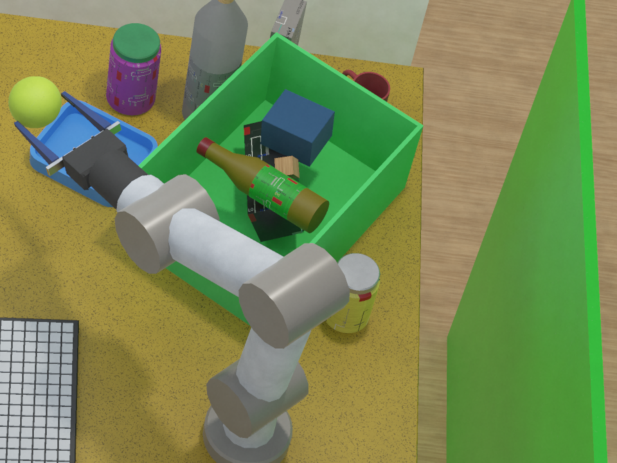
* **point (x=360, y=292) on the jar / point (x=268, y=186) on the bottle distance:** 0.22 meters
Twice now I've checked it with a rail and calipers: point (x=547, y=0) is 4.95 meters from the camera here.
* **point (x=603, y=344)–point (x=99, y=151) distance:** 1.75 meters
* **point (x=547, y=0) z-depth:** 4.95 meters
